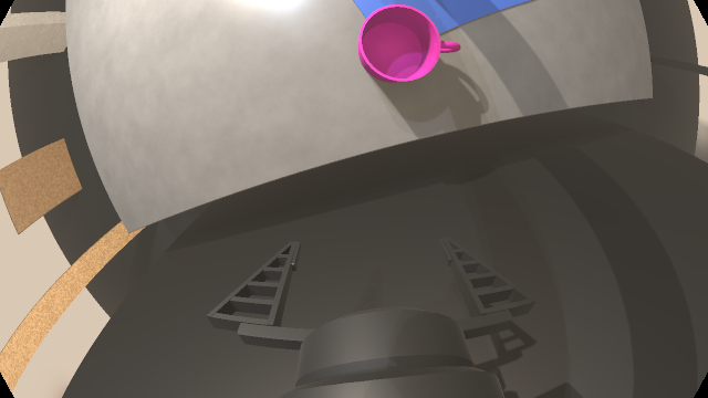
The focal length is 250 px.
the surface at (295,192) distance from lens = 64.9 cm
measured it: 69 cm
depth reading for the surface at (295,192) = 69 cm
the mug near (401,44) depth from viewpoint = 30.1 cm
